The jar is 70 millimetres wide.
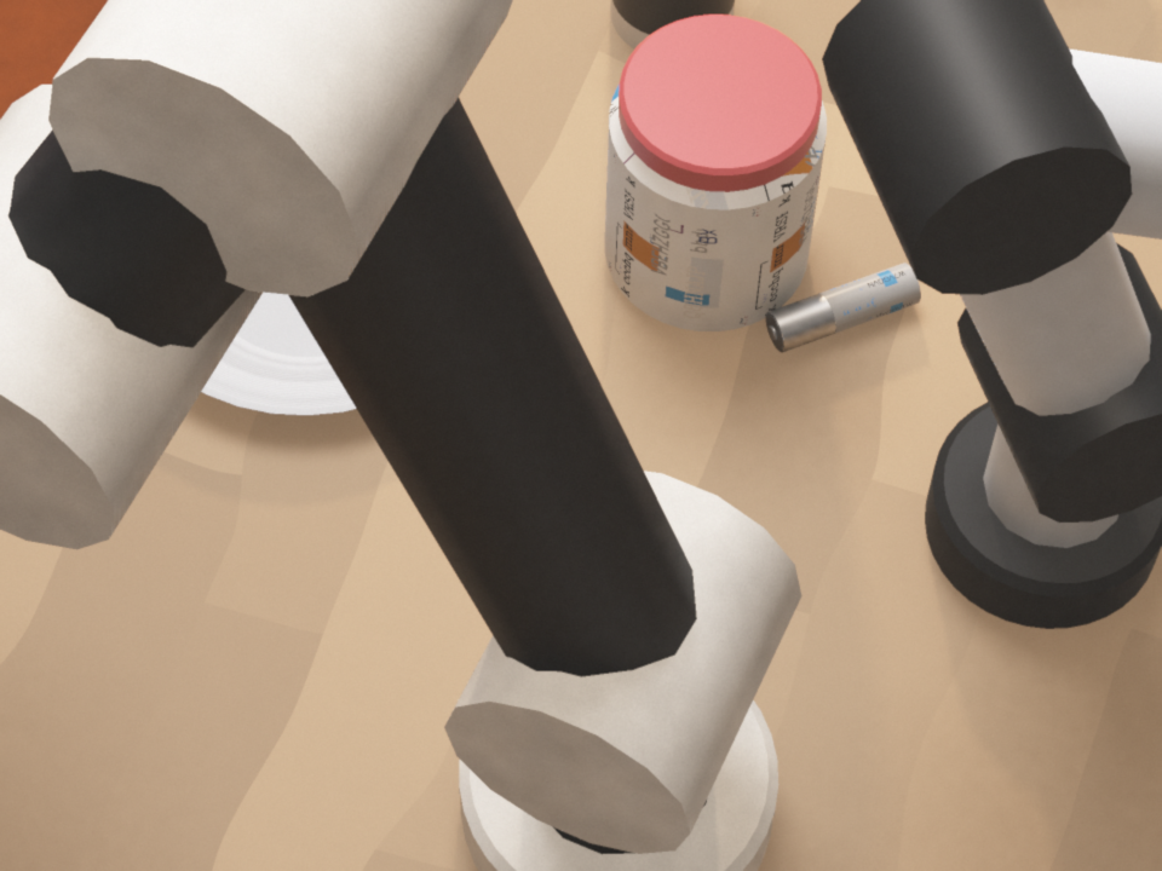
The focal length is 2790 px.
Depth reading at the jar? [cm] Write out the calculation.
Physical size = 7.0 cm, as given
Endpoints: (608, 169), (820, 176)
Size in pixels = sqrt((820 - 608)**2 + (176 - 169)**2) = 212 px
Depth = focal length * physical size / size in pixels = 2790 * 7.0 / 212 = 92.1 cm
